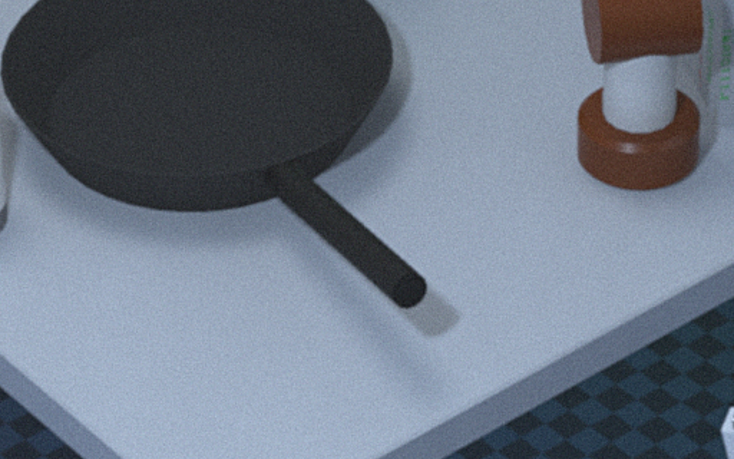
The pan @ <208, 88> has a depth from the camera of 2.53 m.
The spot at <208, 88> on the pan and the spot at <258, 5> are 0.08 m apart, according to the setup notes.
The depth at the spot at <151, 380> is 2.4 m.
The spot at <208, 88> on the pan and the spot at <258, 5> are 0.08 m apart.
